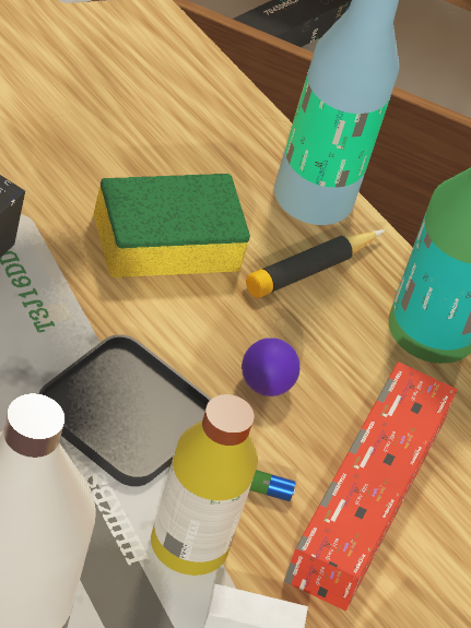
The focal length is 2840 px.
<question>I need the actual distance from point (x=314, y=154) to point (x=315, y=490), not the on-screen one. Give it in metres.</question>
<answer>0.26</answer>
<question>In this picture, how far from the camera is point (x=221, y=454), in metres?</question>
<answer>1.74</answer>
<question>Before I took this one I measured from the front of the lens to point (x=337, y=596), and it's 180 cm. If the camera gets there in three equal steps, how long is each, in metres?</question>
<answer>0.6</answer>
